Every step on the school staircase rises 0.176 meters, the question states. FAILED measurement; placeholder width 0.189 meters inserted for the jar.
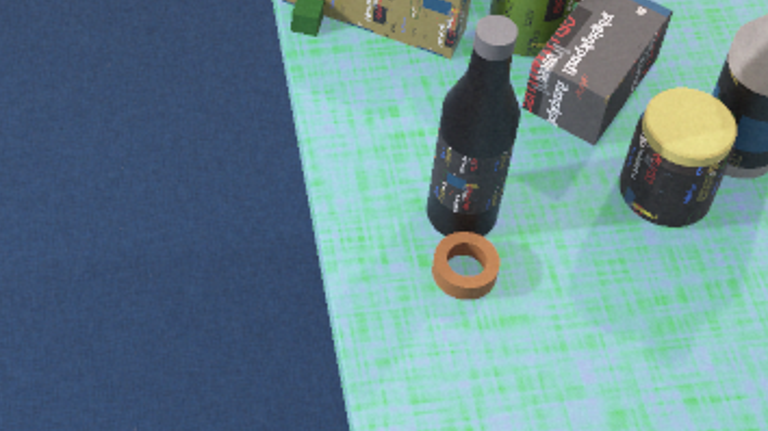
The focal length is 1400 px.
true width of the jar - 0.073 meters.
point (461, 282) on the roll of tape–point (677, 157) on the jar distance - 0.198 meters.
